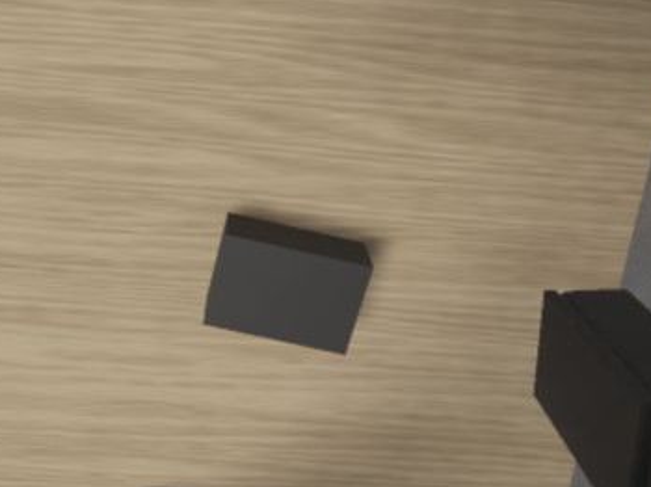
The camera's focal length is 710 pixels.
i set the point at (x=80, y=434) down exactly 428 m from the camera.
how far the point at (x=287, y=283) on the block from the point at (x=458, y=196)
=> About 105 mm apart.
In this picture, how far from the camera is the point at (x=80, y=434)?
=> 428 m can't be right. It looks like about 428 mm.
